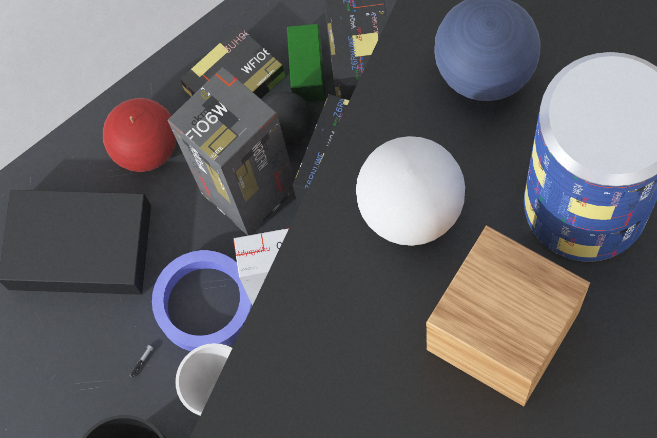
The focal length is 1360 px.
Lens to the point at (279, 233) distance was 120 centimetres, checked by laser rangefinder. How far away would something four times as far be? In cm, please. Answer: 480 cm
